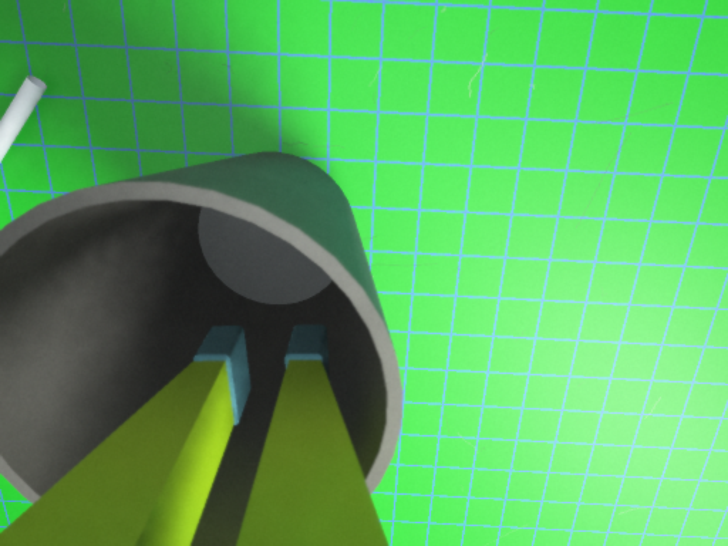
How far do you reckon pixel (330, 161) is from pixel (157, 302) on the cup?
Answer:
Approximately 7.7 cm
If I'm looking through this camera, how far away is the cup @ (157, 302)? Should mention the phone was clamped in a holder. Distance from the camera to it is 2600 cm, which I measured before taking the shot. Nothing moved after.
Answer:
Roughly 17.2 cm. The 2600 cm figure must have the wrong number or unit.
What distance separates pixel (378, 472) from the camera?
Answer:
Approximately 11.1 cm
